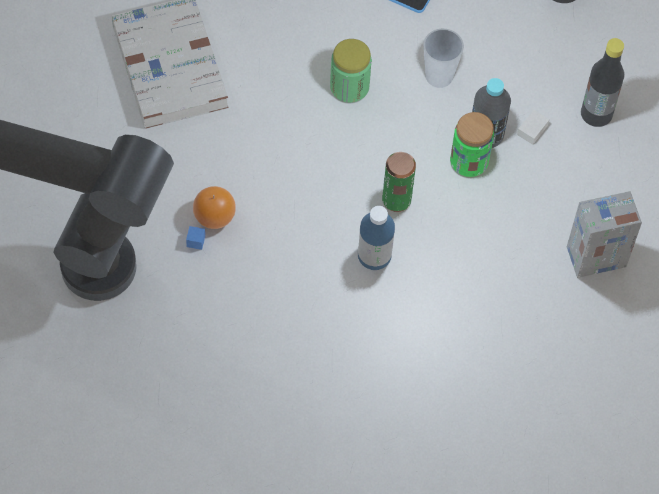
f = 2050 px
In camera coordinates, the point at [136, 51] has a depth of 3.8 metres.
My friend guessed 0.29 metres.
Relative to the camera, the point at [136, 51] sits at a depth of 3.8 metres.
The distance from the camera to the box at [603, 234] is 3.51 metres.
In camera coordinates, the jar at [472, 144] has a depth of 3.63 metres.
